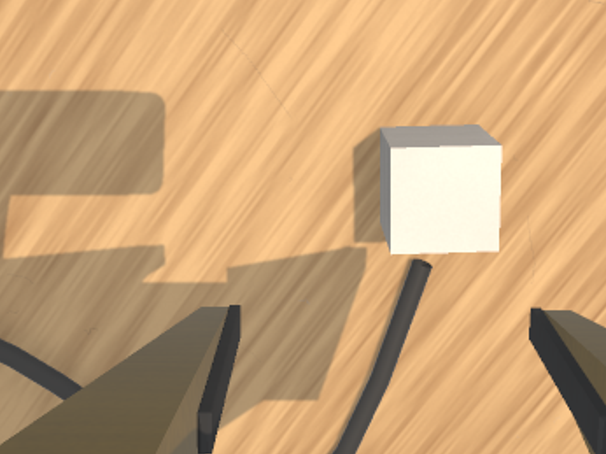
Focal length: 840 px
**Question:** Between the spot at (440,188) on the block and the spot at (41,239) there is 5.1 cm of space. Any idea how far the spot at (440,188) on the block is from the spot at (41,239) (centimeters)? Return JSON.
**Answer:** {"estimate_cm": 5.1}

